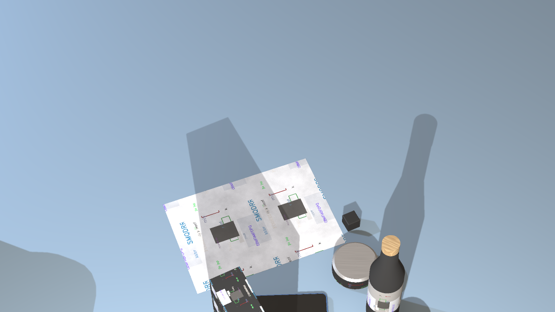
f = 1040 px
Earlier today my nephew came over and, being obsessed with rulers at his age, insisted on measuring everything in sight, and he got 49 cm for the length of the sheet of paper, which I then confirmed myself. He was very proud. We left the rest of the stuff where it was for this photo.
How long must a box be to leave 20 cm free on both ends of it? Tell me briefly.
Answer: Going by the figure you gave, it's 89 cm.
